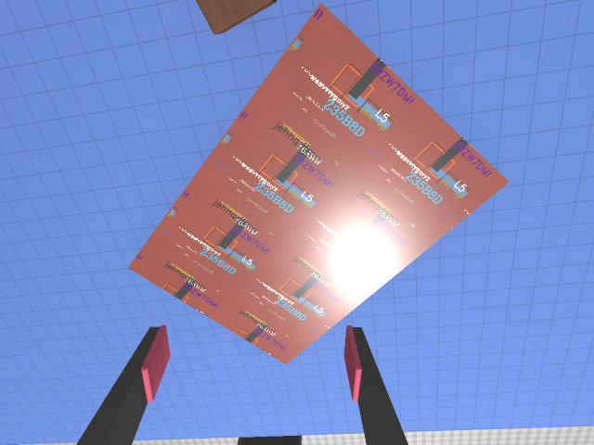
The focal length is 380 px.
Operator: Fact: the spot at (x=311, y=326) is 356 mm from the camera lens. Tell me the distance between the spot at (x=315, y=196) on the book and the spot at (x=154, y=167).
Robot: 131 mm
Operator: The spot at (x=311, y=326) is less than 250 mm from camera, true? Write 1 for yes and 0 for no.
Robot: 0
